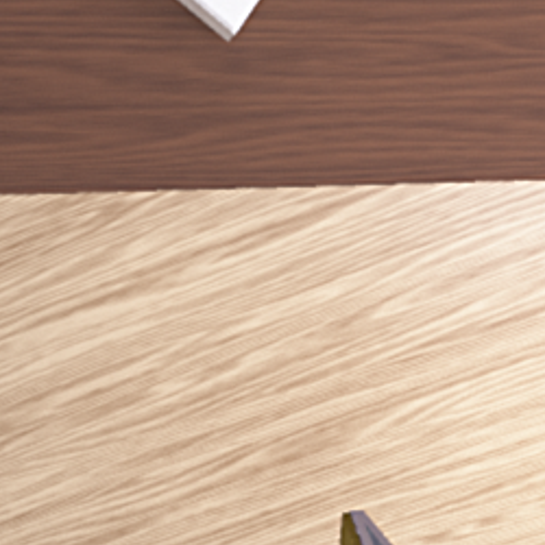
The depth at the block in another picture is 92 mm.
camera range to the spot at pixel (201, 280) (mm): 252
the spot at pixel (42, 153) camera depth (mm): 224
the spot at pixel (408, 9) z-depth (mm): 228
